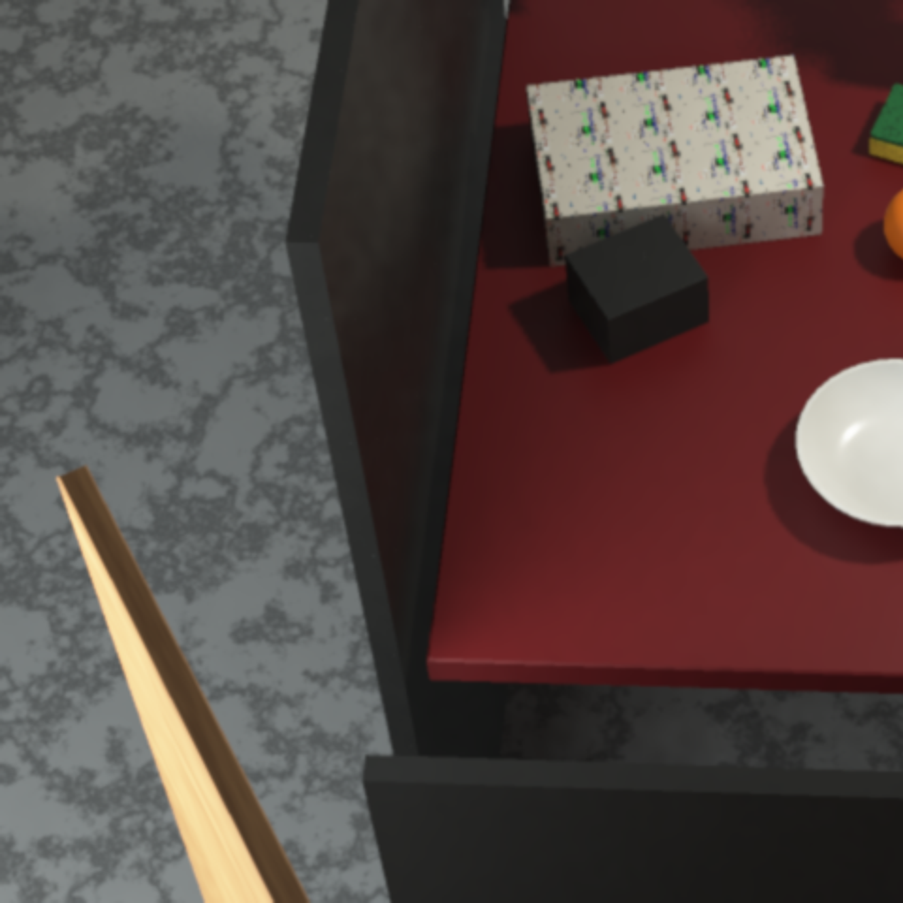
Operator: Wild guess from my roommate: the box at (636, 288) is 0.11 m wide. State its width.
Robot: 0.1 m
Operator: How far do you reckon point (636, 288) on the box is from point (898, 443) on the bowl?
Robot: 0.24 m
